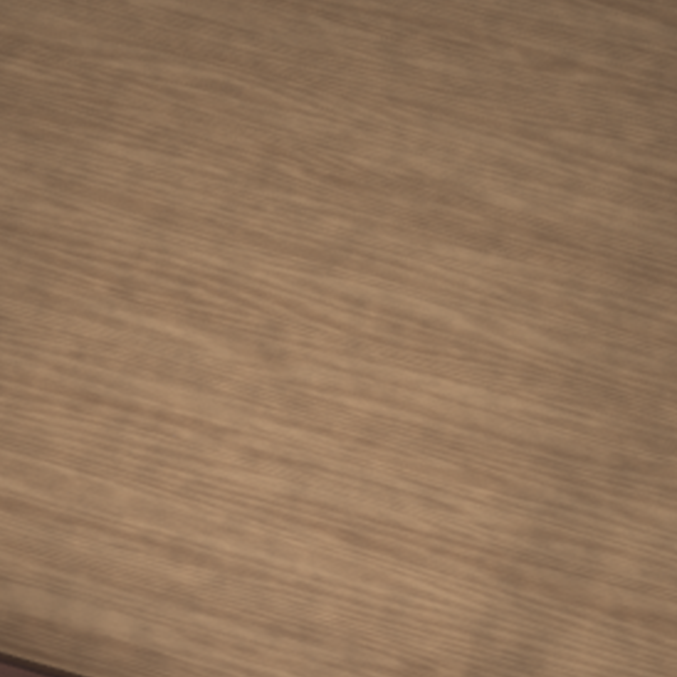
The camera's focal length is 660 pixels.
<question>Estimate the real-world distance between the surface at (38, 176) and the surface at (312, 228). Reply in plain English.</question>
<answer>The distance is about 562 millimeters.</answer>
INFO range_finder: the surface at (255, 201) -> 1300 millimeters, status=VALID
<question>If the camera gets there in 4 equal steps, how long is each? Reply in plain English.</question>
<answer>Going by the figure you gave, it's 325 millimeters.</answer>
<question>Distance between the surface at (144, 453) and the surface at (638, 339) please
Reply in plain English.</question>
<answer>Straight line: 917 millimeters.</answer>
